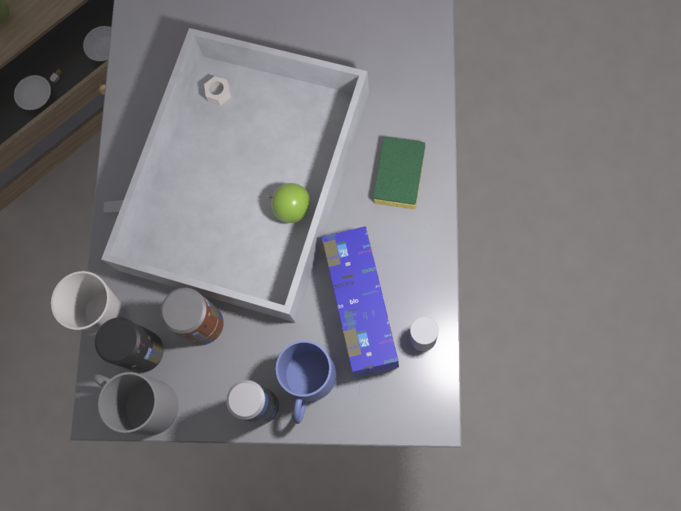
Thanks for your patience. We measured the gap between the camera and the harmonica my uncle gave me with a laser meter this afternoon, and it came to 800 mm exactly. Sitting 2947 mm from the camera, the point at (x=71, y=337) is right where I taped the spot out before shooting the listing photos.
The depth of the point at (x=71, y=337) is 2947 mm.
